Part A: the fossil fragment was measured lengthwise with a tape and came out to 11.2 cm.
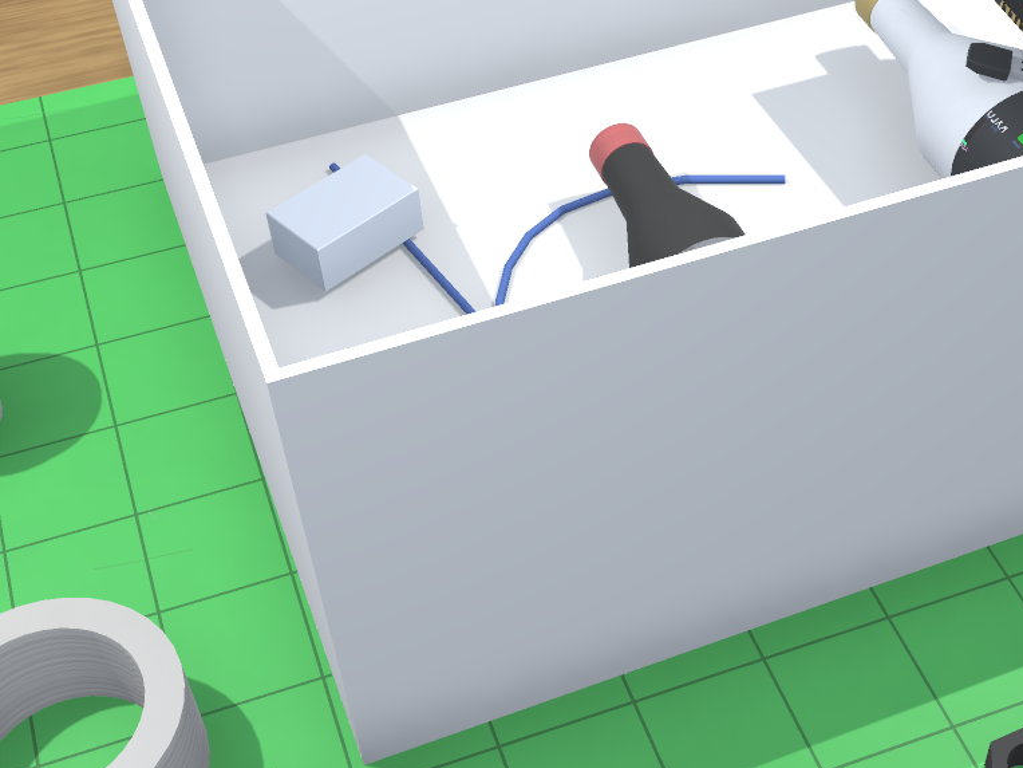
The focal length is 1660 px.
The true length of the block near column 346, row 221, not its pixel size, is 7.4 cm.
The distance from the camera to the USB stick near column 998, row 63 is 82.3 cm.
